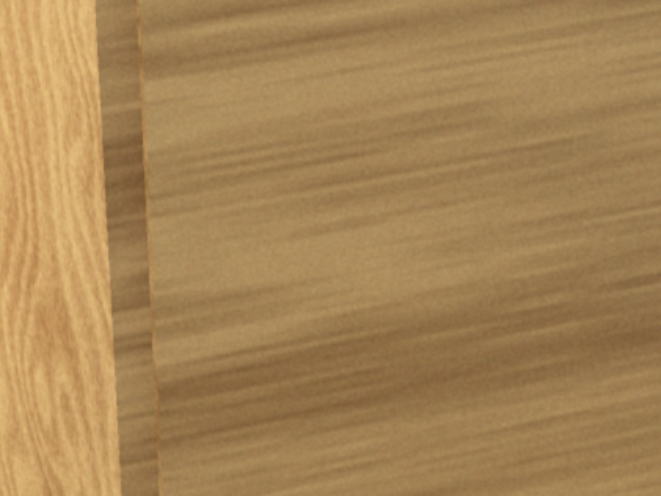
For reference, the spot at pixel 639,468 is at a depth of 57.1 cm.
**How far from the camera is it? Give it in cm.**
Depth: 57.1 cm.

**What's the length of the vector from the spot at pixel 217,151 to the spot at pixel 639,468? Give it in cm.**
It comes to 12.6 cm.

